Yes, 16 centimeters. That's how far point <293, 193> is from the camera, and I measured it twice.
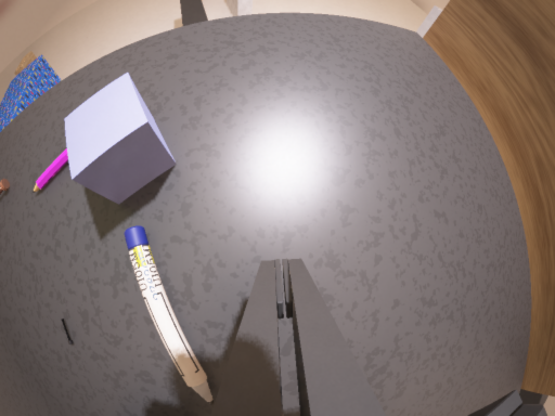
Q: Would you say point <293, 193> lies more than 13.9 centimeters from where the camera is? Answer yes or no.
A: yes
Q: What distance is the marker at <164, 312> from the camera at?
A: about 11.5 centimeters
